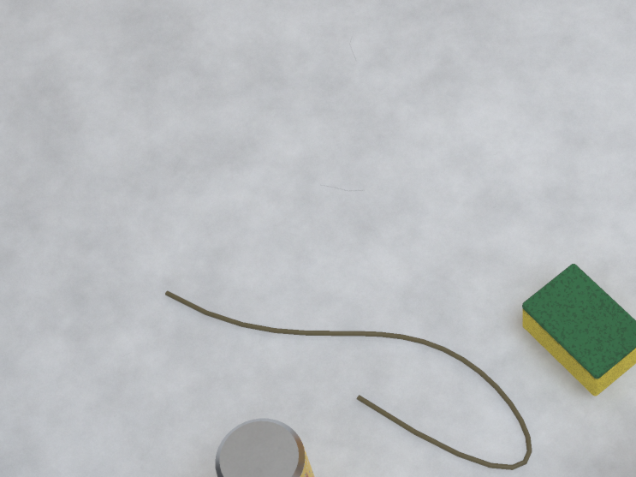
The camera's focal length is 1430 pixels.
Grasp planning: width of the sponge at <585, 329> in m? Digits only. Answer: 0.067
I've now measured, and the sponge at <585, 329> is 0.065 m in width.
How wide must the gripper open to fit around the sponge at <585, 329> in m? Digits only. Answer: 0.065
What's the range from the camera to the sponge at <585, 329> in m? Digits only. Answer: 1.124
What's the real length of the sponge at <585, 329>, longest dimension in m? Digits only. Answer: 0.094
